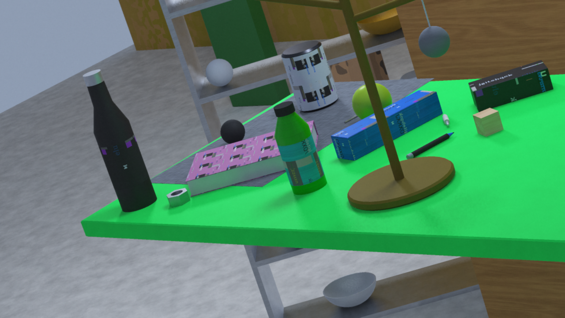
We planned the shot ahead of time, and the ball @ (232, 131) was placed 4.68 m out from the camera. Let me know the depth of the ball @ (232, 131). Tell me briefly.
The camera depth at the ball @ (232, 131) is 4.68 m.
